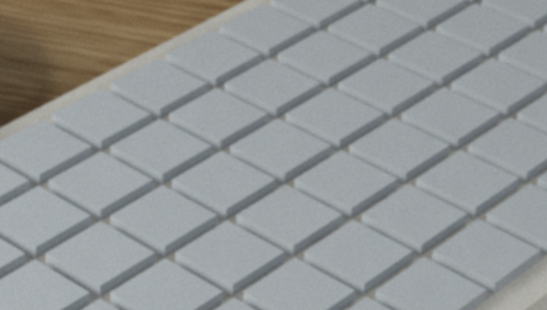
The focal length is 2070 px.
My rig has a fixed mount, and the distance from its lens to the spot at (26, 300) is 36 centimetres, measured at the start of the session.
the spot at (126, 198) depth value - 39 centimetres
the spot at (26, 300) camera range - 36 centimetres
